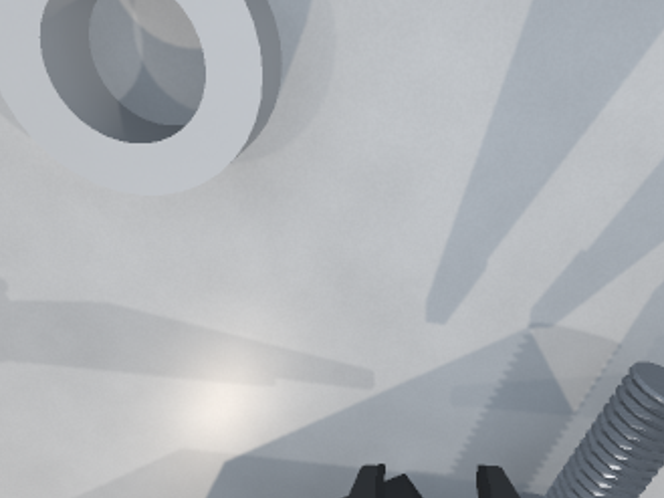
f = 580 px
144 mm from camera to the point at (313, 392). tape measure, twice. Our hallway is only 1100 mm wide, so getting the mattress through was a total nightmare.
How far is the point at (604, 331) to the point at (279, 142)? I get 84 mm.
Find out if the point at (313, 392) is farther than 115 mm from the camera Yep.
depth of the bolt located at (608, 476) It's 115 mm away.
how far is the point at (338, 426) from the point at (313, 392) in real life Straight line: 12 mm.
